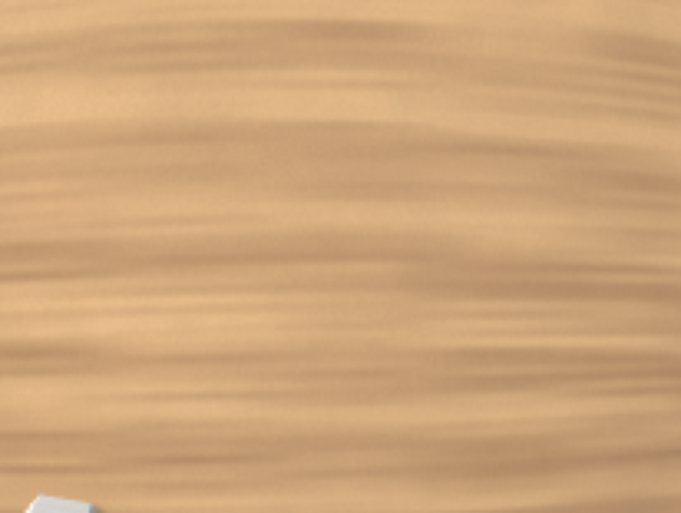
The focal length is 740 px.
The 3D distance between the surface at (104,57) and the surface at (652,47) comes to 11 centimetres.
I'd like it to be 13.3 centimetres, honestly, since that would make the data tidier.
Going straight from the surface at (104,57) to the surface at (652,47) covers 11 centimetres.
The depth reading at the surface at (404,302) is 14.2 centimetres.
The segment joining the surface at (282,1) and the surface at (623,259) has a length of 8.4 centimetres.
